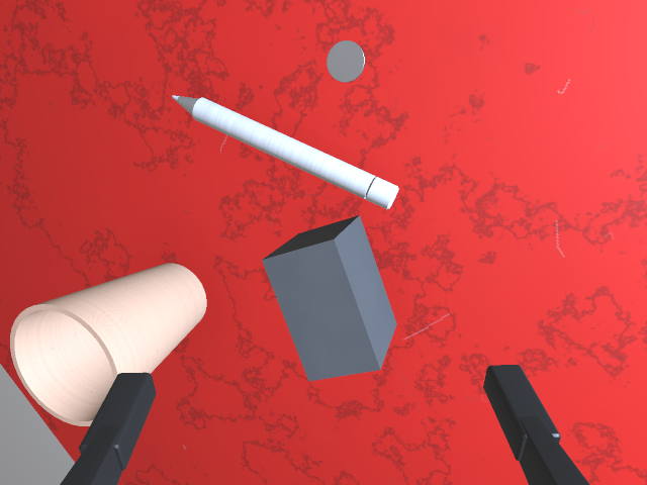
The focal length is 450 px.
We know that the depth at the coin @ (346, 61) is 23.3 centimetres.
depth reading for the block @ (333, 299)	21.8 centimetres
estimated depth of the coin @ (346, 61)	23.3 centimetres
